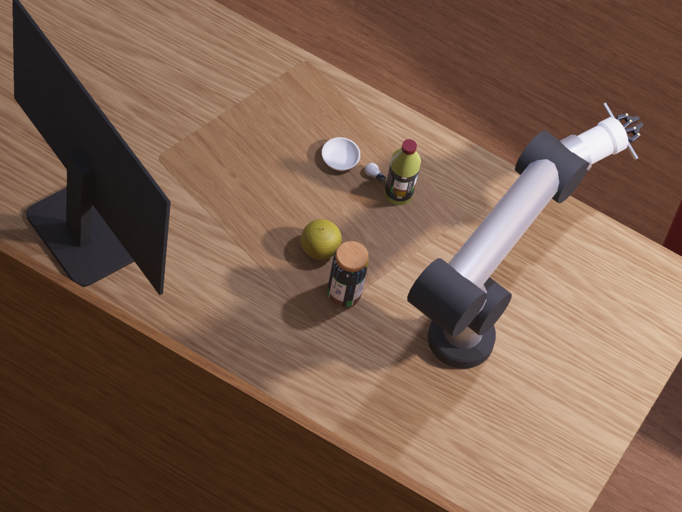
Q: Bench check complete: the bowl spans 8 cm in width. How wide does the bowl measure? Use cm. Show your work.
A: Real size = 8.0 cm, as given
No estimate is needed, so the answer is 8.0 cm.
